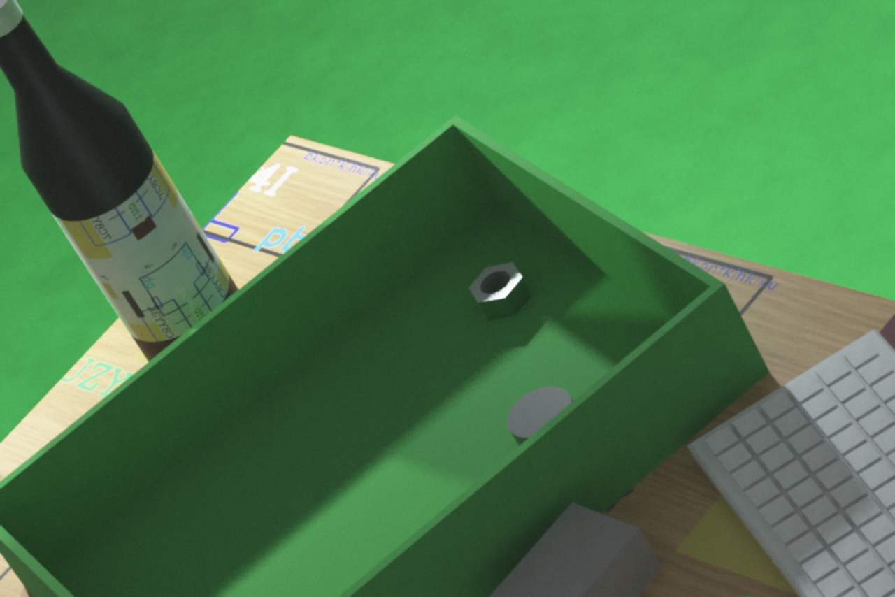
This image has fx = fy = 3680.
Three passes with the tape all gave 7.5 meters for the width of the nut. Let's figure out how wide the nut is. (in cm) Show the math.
7.5 meters can't be right, so I'll go by the picture.
Depth ≈ 230.5 cm
Endpoints: (478, 304), (522, 279)
Apparent size = √((522 − 478)² + (304 − 279)²) = 51 px
Real size = depth × apparent size / focal length = 230.5 × 51 / 3680 = 3.2 cm
